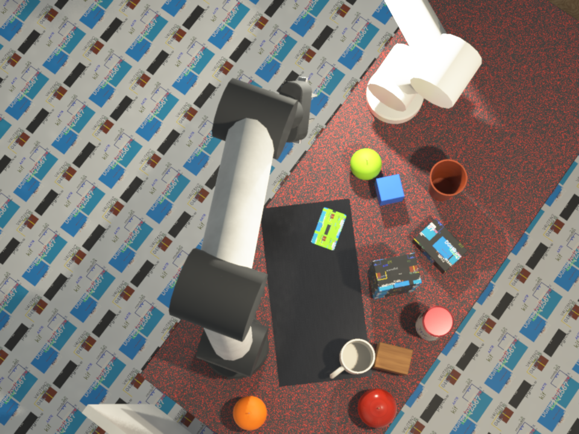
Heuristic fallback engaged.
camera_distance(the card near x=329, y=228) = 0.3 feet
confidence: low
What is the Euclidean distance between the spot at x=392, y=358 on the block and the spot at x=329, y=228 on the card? 1.1 feet
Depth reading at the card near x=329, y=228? 7.1 feet
